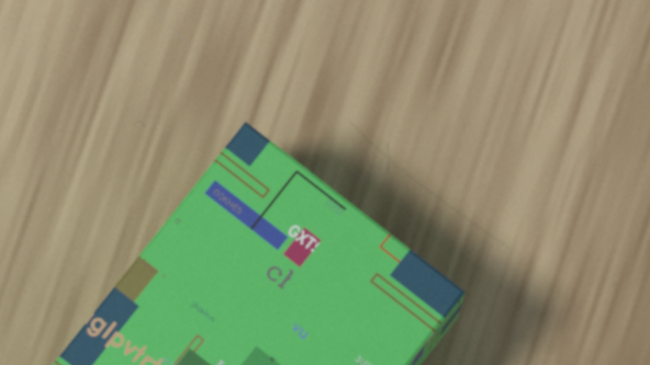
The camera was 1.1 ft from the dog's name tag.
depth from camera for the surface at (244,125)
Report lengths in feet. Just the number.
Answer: 4.6
